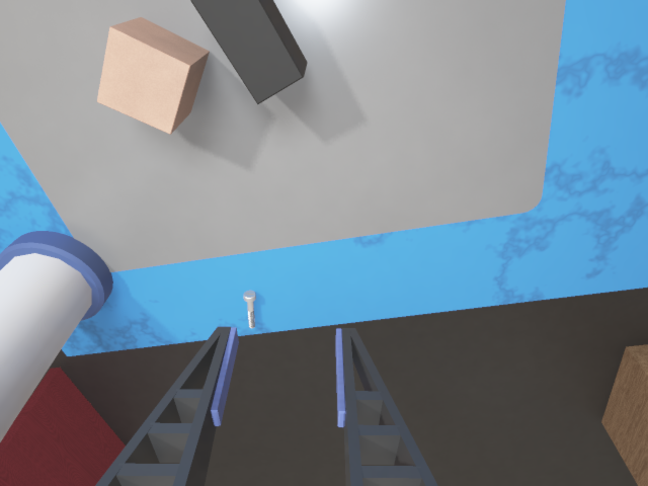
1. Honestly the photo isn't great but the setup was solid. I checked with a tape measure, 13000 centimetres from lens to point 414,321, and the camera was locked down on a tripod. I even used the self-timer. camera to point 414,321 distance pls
13000 centimetres can't be right. It looks like about 171 centimetres.
